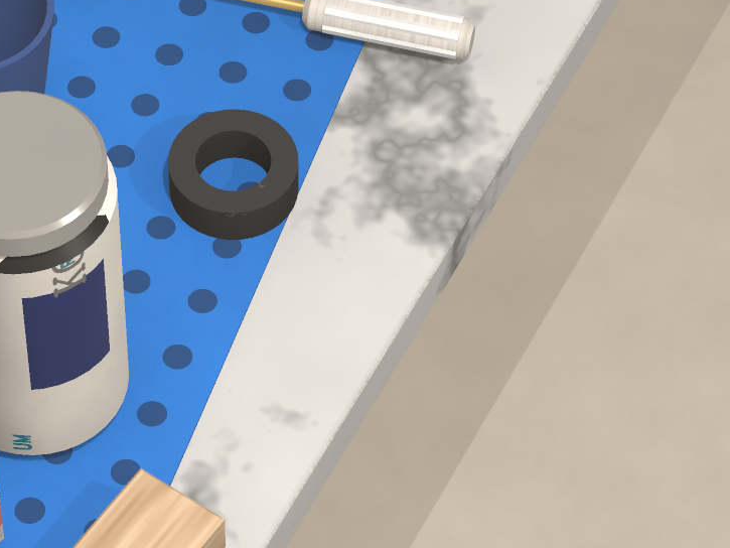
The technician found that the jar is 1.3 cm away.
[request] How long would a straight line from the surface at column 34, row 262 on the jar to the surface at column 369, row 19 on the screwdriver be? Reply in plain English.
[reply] I'd say 0.3 metres.
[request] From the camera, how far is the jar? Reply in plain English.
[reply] 1.3 cm can't be right. It looks like about 1.3 metres.
